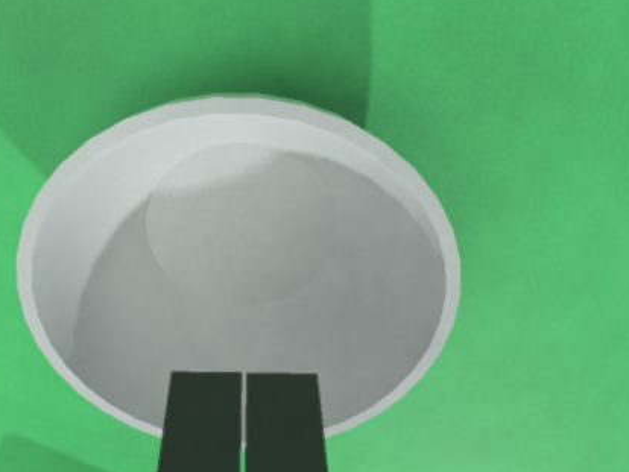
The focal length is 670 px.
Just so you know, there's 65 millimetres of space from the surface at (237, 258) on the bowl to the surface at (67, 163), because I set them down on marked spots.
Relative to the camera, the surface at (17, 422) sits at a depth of 223 millimetres.
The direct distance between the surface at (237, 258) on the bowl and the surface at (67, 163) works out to 65 millimetres.
